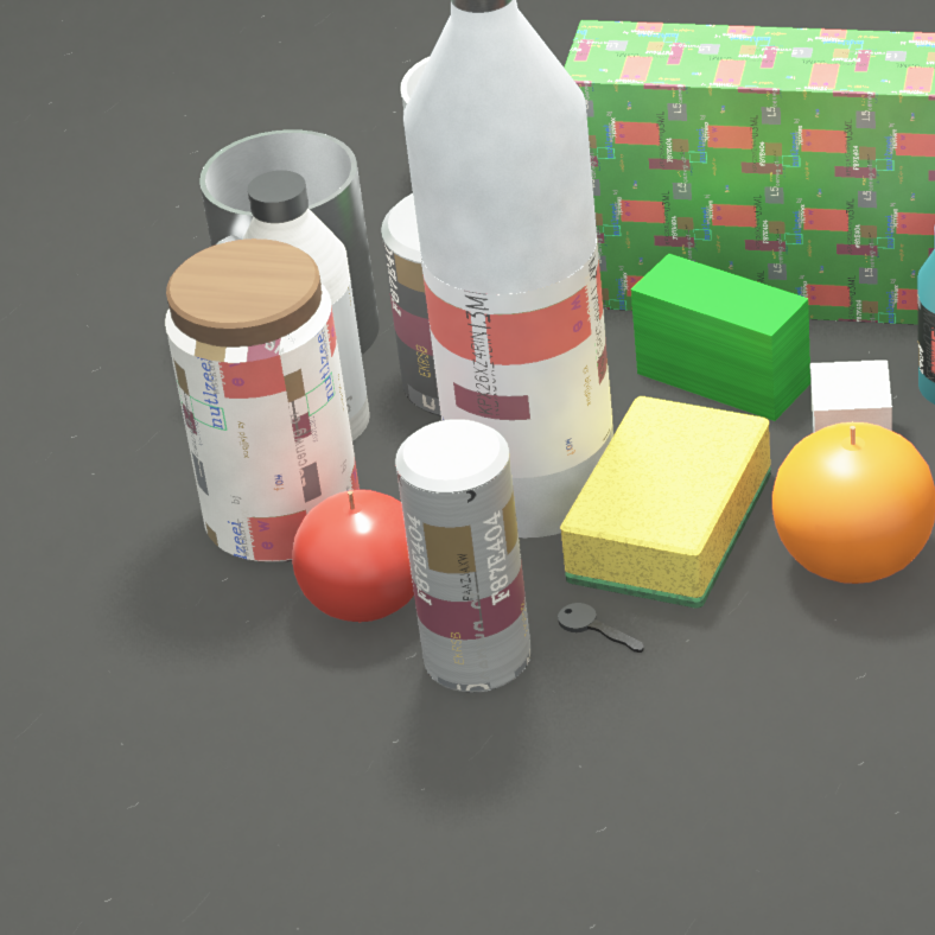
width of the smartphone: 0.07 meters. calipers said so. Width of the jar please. 0.08 meters
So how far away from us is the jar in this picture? 1.5 meters
